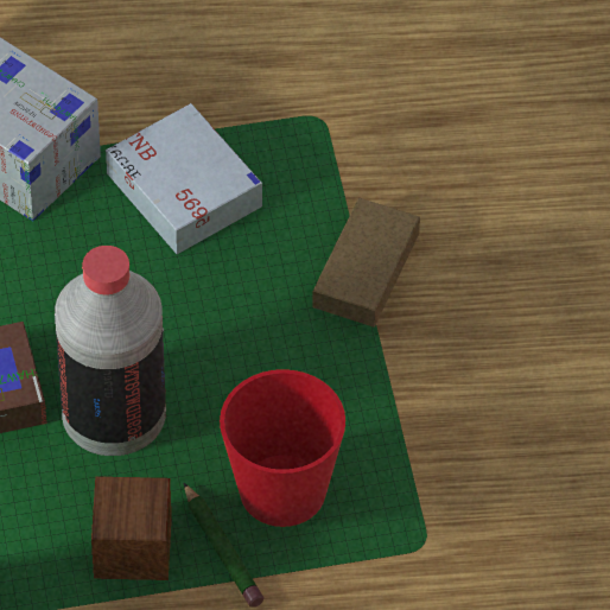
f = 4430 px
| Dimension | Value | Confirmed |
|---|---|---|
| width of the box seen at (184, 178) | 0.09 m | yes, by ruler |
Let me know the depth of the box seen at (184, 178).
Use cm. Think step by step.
Actual size = 9.0 cm (from the question)
Opposite edges: (142, 129), (225, 225)
Size in the image = √((225 − 142)² + (225 − 129)²) = 127 px
Depth = focal length × actual size ÷ size in the image = 4430 × 9.0 ÷ 127 = 313.9 cm
